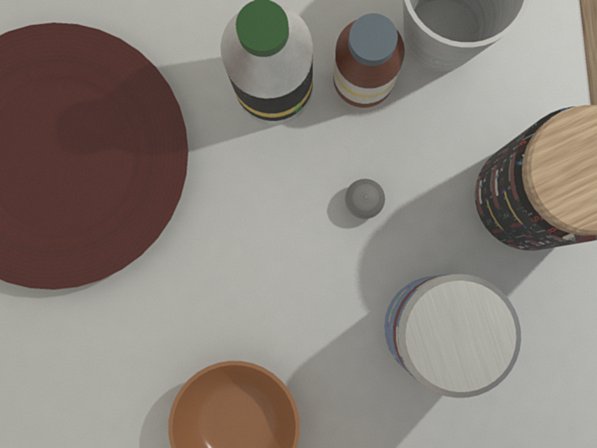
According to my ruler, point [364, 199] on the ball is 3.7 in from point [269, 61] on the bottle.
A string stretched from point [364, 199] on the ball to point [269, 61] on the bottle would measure 3.7 in.
